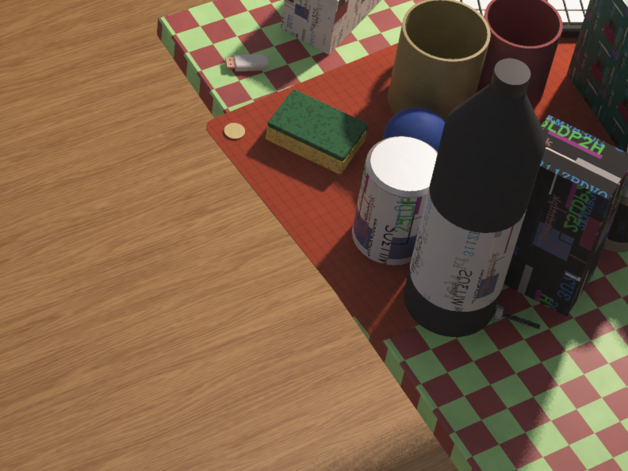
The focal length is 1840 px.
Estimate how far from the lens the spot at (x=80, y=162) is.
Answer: The spot at (x=80, y=162) is at a depth of 300 cm.
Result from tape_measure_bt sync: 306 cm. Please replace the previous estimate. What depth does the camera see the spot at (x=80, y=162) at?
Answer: Measured from the camera, the spot at (x=80, y=162) is 306 cm away.
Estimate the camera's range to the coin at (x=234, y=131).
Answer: Relative to the camera, the coin at (x=234, y=131) sits at a depth of 188 cm.
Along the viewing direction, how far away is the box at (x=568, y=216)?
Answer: In camera coordinates, the box at (x=568, y=216) has a depth of 168 cm.
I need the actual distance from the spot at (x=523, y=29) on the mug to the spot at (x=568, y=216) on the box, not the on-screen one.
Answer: A straight line from the spot at (x=523, y=29) on the mug to the spot at (x=568, y=216) on the box would be 33 cm long.
